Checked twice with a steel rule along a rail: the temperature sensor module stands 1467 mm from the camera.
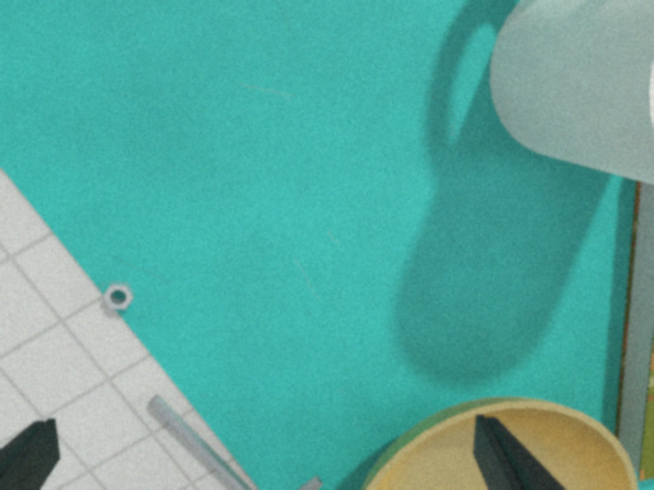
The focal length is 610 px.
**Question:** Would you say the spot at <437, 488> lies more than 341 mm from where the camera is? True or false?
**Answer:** false

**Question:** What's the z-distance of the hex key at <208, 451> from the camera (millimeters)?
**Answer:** 265

